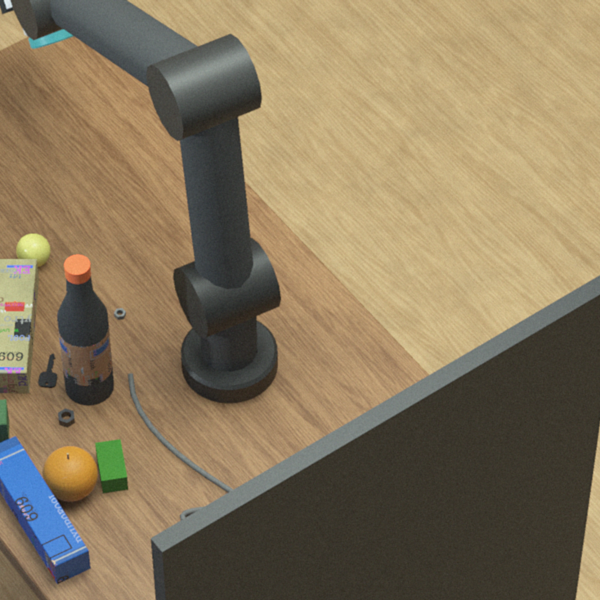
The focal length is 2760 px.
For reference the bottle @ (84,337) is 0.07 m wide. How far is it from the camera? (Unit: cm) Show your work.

Actual size = 7.0 cm (your figure)
Edge pixels: (59, 332), (108, 327)
Size in the image = sqrt((108 - 59)^2 + (332 - 327)^2) = 49 px
Distance = focal length * actual size / size in the image = 2760 * 7.0 / 49 = 394.3 cm
